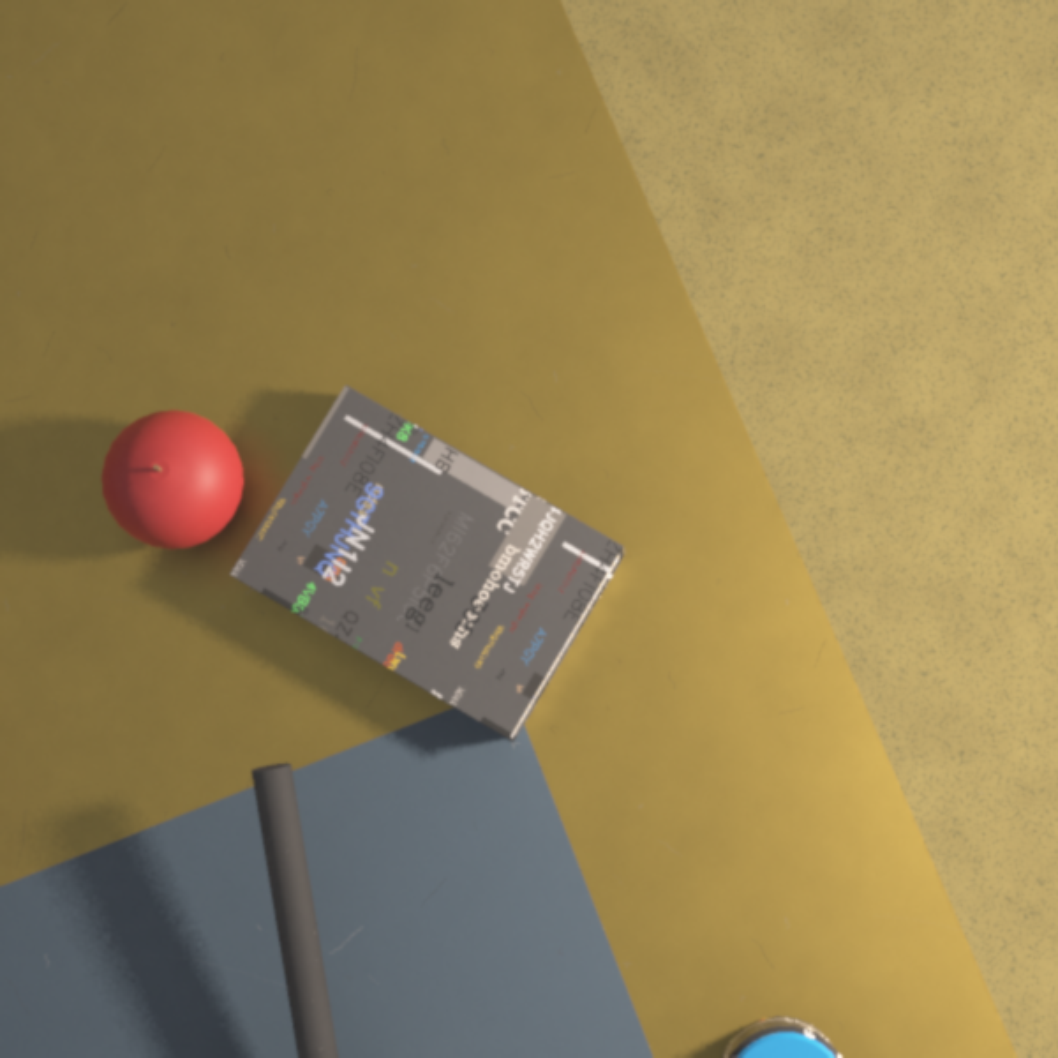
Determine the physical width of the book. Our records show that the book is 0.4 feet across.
0.4 feet

